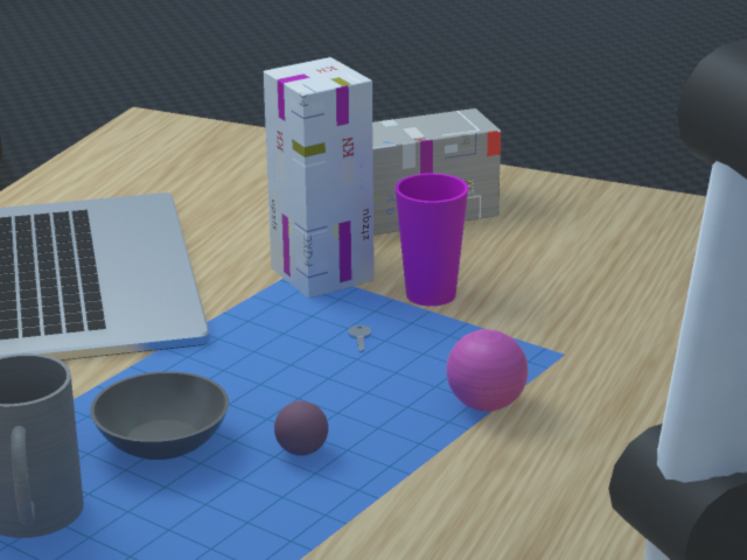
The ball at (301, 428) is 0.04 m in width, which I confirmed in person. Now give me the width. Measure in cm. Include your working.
True size = 4.0 cm (as stated)
There's nothing to calculate: the width is 4.0 cm.
